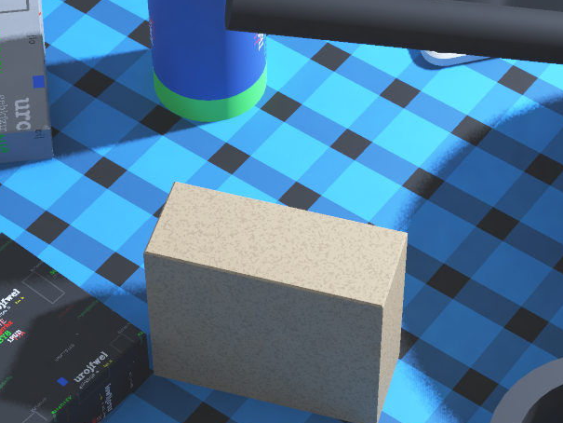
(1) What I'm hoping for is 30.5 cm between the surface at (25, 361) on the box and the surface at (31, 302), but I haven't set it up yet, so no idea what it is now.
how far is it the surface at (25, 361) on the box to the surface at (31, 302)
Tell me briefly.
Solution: I get 3.1 cm.
